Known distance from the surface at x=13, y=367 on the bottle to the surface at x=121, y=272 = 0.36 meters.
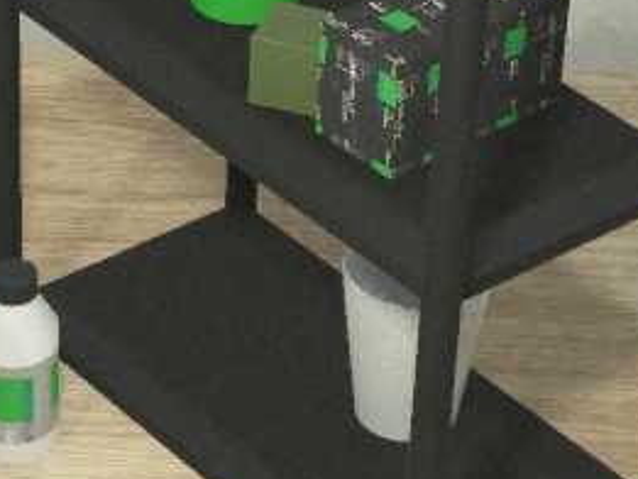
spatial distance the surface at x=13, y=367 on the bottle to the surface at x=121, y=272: 0.36 meters
